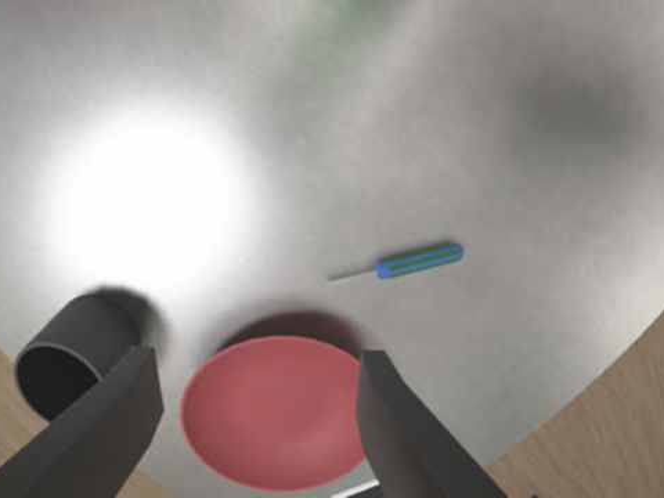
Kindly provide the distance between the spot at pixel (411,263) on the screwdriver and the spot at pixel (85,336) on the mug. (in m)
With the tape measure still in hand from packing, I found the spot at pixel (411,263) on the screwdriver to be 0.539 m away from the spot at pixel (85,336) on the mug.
0.539
